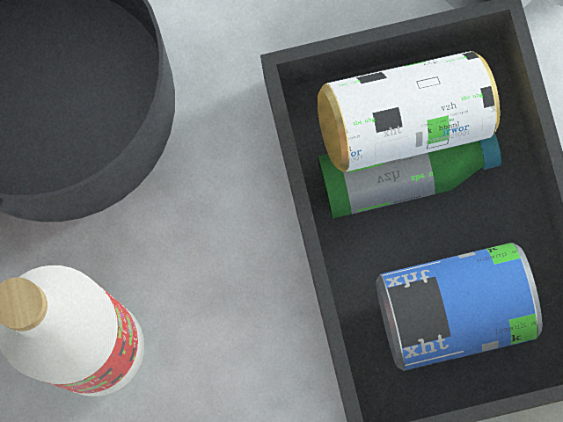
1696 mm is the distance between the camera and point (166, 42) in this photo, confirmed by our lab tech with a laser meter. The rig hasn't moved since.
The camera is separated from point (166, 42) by 1696 mm.
